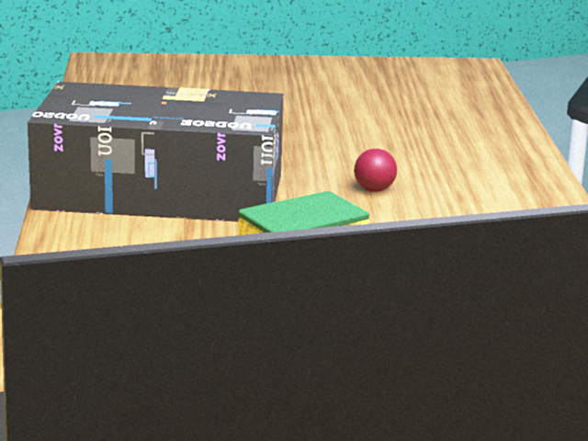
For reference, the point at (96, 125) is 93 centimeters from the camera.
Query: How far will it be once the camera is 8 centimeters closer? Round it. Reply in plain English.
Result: That comes to 85 centimeters.
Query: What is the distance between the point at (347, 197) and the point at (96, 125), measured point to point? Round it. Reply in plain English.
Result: Straight line: 18 centimeters.
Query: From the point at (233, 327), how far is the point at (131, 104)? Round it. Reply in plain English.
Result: I get 47 centimeters.
